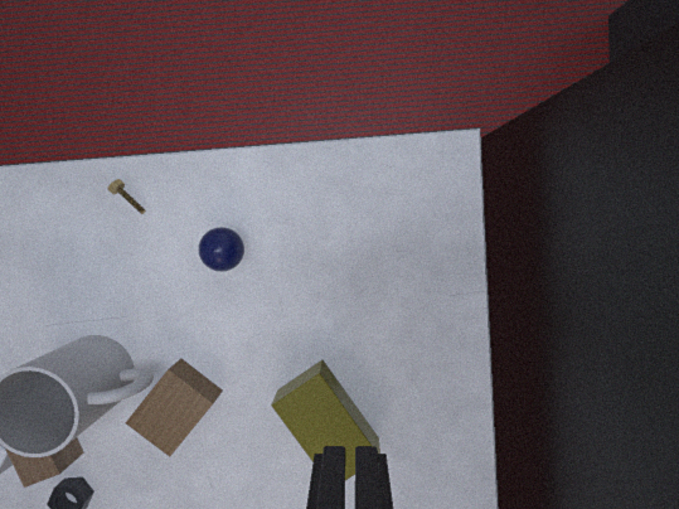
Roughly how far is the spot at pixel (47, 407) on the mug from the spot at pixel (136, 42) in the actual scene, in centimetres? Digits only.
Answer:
115.2
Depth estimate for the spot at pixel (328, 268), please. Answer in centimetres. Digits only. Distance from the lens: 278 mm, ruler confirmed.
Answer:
27.8
